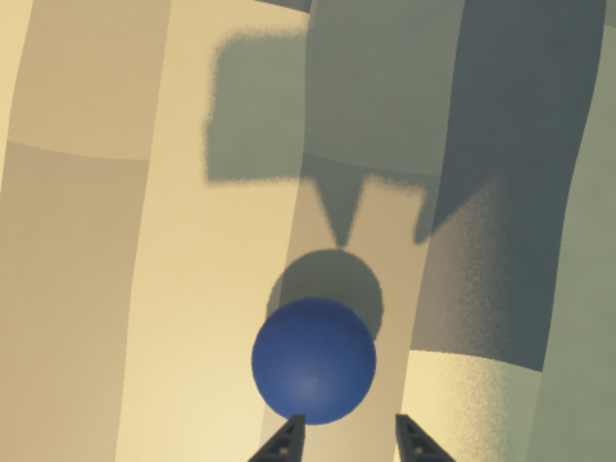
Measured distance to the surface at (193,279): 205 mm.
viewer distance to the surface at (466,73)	199 mm
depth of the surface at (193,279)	205 mm
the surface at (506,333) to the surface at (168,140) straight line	148 mm
